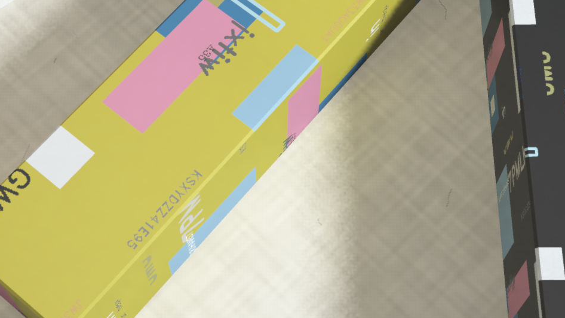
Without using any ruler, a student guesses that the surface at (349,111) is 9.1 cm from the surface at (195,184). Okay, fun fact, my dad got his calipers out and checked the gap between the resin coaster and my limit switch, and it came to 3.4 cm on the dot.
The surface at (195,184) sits 30.9 cm from the camera.
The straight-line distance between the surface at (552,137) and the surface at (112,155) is 12.5 cm.
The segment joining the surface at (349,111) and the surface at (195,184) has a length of 7.4 cm.
